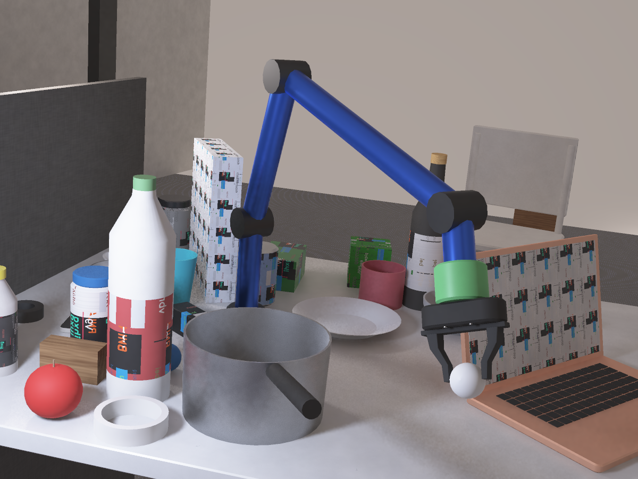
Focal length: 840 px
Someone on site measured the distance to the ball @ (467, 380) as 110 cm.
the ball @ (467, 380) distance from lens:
110 cm
